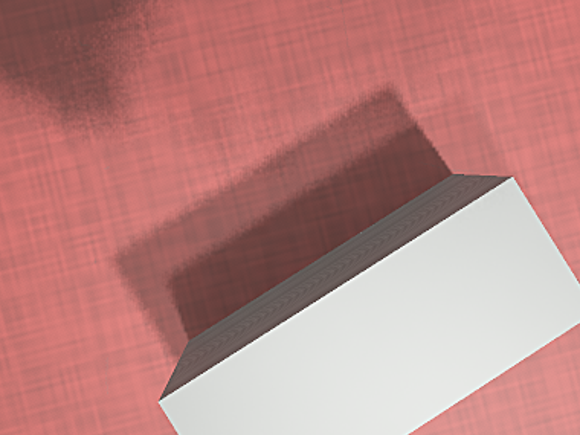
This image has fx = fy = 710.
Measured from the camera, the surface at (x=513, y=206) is 7.8 inches away.
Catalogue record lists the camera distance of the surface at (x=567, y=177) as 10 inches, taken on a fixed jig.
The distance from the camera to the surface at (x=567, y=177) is 10 inches.
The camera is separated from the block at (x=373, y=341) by 7.5 inches.
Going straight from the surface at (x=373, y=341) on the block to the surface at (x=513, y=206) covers 2 inches.
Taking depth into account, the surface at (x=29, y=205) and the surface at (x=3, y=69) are 1.9 inches apart.
